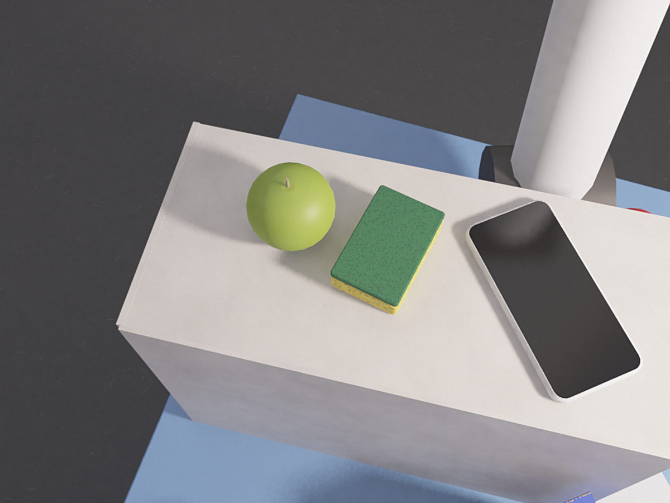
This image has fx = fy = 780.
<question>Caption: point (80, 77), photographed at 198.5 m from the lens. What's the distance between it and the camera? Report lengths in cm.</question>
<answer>Roughly 198.5 cm. The 198.5 m figure must have the wrong number or unit.</answer>
